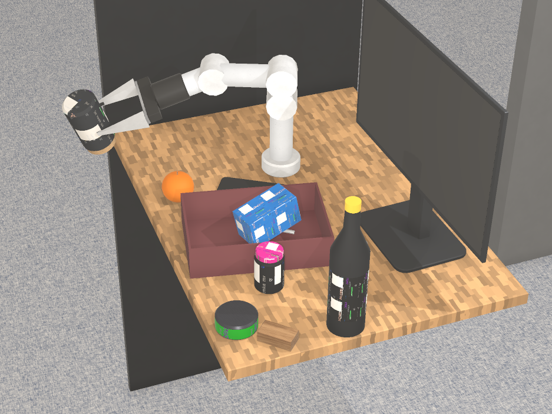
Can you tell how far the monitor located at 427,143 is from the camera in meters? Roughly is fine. 2.3 m
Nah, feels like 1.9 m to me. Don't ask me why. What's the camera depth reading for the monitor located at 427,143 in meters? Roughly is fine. 2.3 m
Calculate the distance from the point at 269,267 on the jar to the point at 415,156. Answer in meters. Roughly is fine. 0.4 m
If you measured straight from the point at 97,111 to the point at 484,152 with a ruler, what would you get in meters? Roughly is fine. 0.9 m
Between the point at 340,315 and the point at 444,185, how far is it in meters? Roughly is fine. 0.3 m
